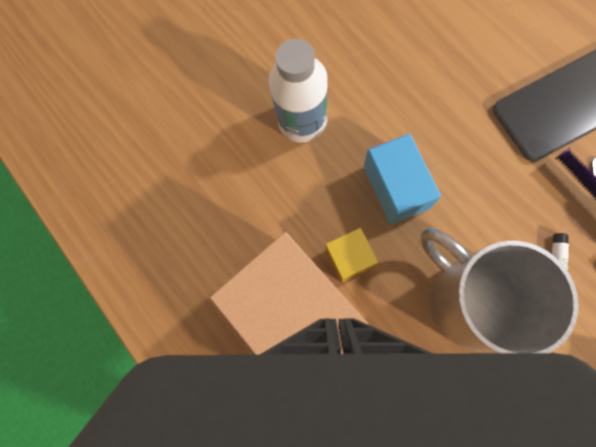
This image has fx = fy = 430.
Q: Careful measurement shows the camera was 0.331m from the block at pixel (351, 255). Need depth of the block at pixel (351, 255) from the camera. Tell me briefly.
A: Using the given value, 0.331m.
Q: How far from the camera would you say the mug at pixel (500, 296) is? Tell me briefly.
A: Depth: 0.342m.
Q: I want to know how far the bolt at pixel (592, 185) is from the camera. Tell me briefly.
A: The depth is 0.34m.
